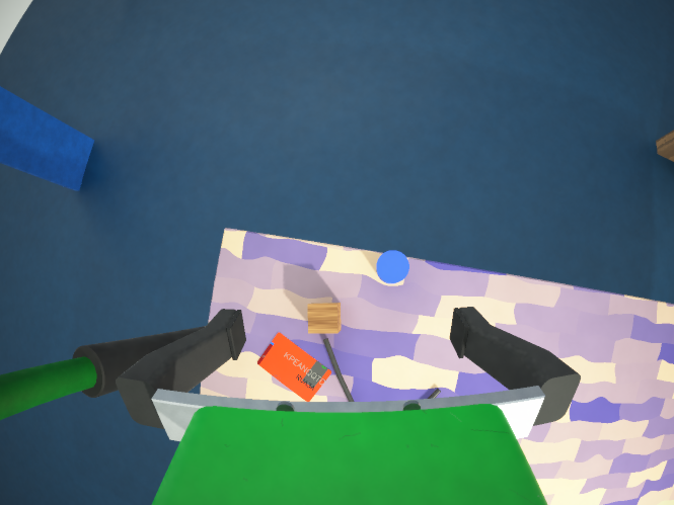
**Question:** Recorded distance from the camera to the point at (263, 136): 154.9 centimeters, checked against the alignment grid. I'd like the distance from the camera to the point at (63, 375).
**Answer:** 39.7 centimeters.

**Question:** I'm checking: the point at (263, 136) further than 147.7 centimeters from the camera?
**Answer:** Yep.

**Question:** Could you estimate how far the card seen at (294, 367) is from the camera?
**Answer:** 46.1 centimeters.

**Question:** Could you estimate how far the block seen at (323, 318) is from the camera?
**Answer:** 42.8 centimeters.

